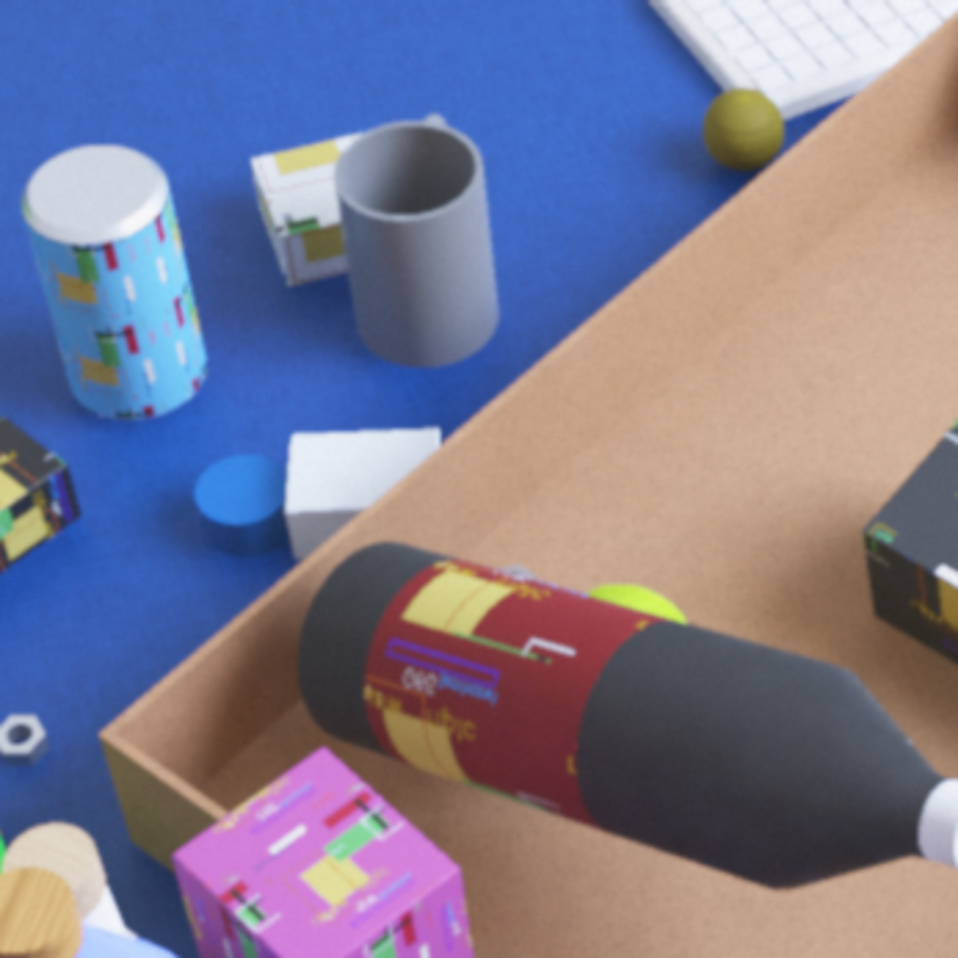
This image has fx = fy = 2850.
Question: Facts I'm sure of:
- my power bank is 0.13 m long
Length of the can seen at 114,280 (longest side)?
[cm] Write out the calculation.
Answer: Depth ≈ 133.8 cm
Edge pixels: (82, 150), (149, 416)
Size in the image = √((149 − 82)² + (416 − 150)²) = 274 px
Real size = depth × size in the image / focal length = 133.8 × 274 / 2850 = 12.9 cm
